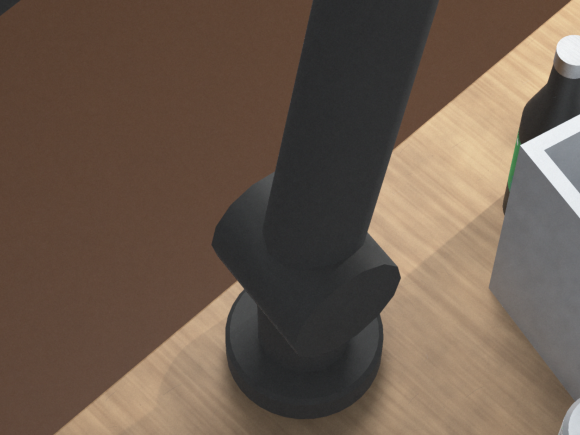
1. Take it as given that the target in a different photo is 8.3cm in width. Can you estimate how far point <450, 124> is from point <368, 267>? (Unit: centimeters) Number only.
34.5
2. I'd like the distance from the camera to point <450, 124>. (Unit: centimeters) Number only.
145.4
